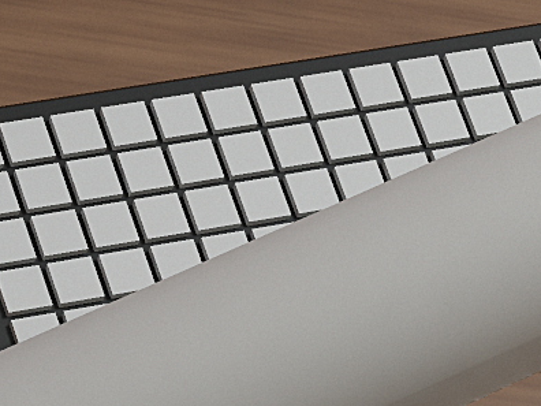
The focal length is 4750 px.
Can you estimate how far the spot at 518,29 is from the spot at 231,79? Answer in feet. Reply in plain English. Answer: The segment joining the spot at 231,79 and the spot at 518,29 has a length of 0.4 ft.
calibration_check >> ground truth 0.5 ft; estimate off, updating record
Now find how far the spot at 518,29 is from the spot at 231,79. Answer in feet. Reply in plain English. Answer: The straight-line distance between the spot at 231,79 and the spot at 518,29 is 0.5 ft.
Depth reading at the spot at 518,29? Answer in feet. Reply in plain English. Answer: Relative to the camera, the spot at 518,29 sits at a depth of 7.6 ft.
